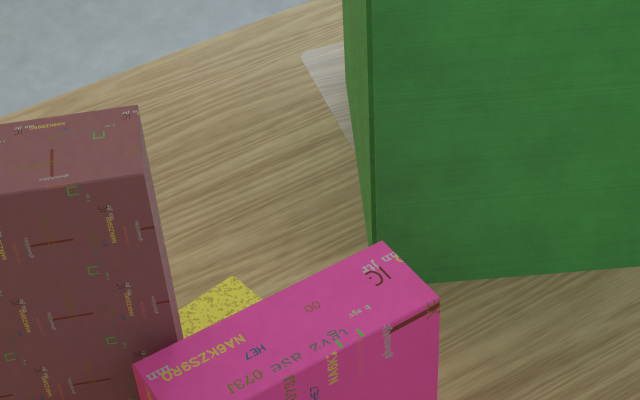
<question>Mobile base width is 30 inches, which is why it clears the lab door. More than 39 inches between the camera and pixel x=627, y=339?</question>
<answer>no</answer>
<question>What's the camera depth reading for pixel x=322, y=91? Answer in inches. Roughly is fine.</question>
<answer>43 inches</answer>
